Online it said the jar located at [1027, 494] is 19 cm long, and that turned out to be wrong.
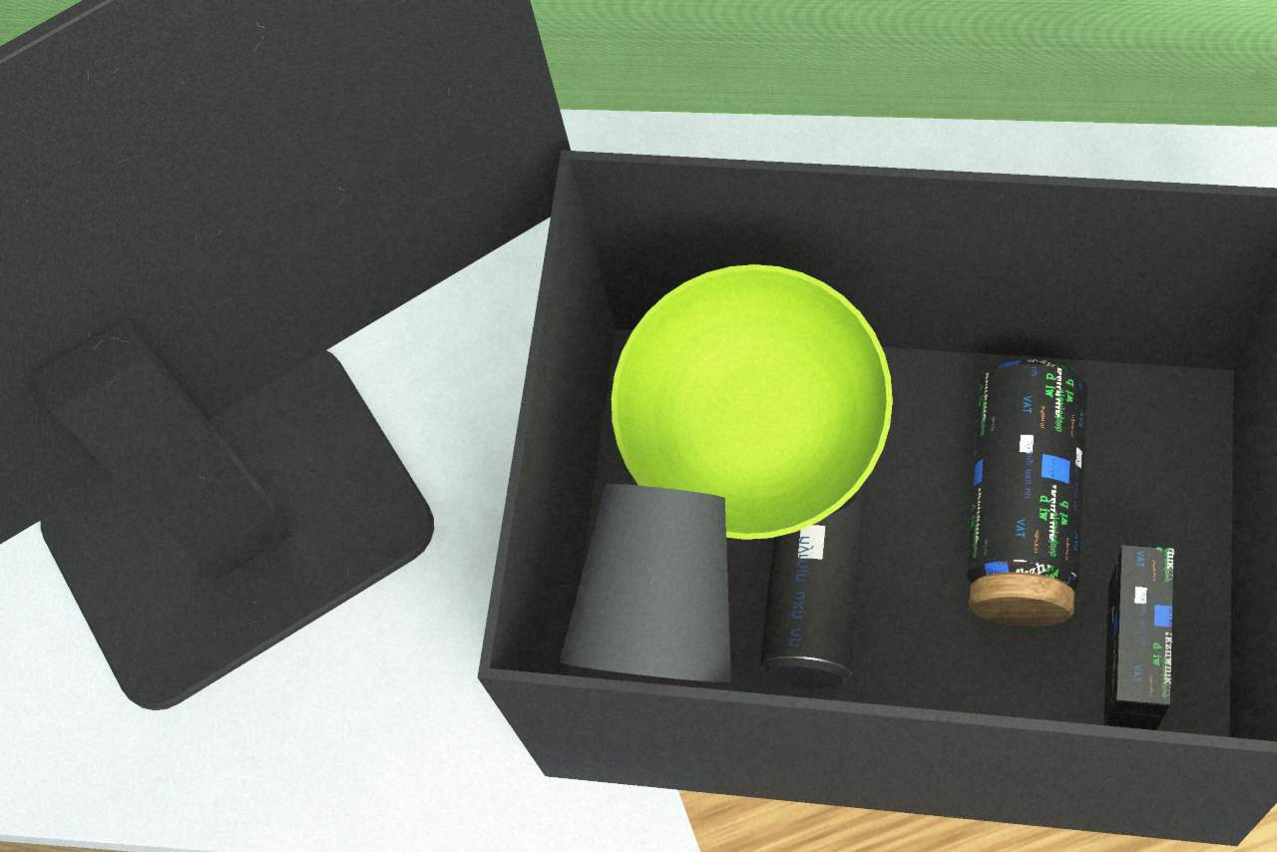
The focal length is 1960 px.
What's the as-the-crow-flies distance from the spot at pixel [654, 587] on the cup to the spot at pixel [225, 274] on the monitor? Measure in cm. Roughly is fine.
Around 28 cm, point to point.
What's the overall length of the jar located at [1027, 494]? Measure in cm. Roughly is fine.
close to 16 cm
